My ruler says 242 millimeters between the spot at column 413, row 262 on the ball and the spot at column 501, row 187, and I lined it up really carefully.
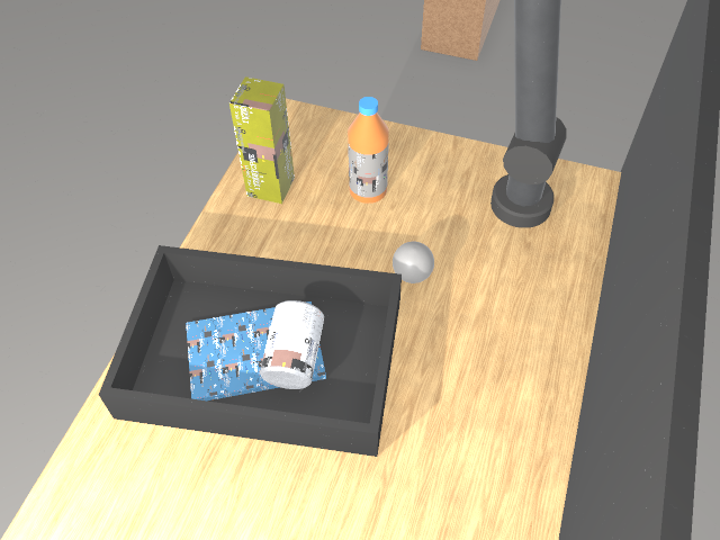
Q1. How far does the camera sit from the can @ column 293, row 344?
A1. That's 1026 millimeters.

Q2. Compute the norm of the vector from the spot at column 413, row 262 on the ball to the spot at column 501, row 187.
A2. Based on your figure, 242 millimeters.

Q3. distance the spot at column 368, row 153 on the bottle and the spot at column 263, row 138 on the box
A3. Straight line: 169 millimeters.

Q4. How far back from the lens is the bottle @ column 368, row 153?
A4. It's 1200 millimeters away.

